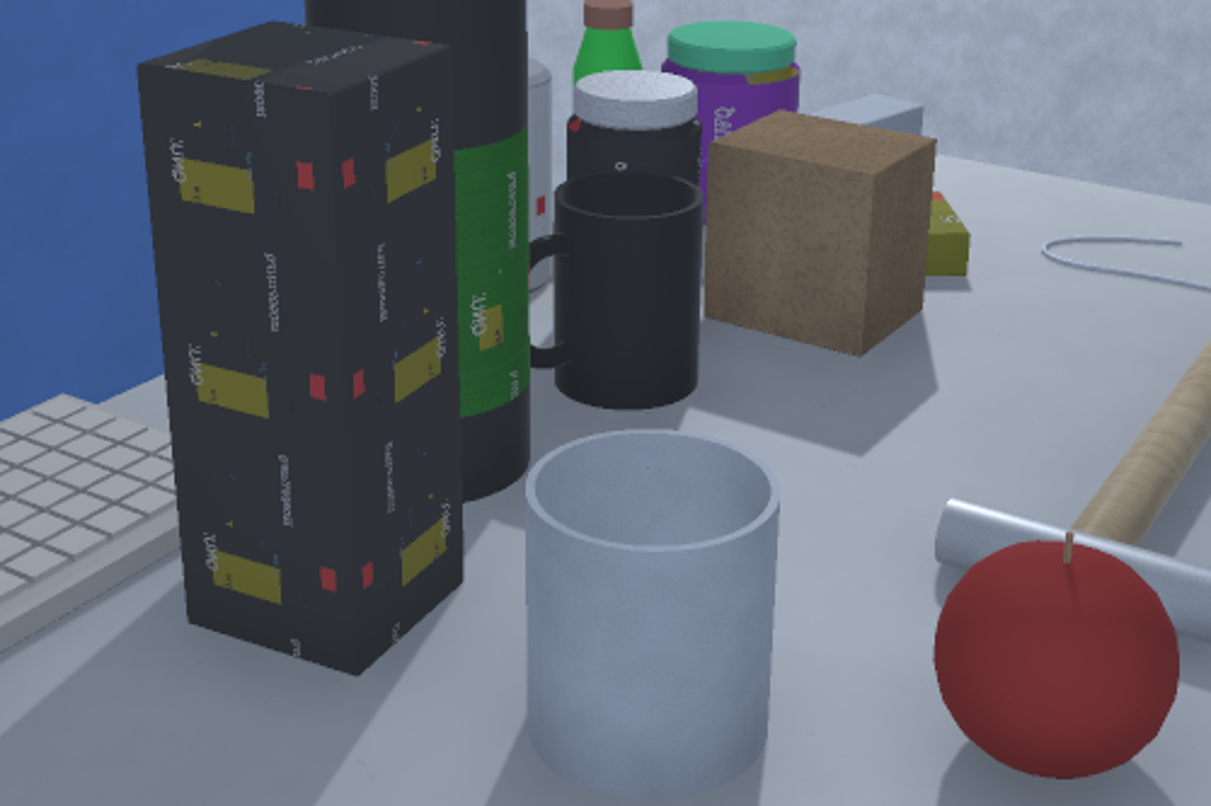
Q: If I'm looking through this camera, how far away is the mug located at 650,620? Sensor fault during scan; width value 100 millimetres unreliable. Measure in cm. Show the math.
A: True size ≈ 7.9 cm
Opposite edges: (526, 613), (773, 613)
Apparent size = 773 − 526 = 247 px
Focal length ≈ 1730 px
Depth = focal length × true size ÷ apparent size = 1730 × 7.9 ÷ 247 = 55.3 cm
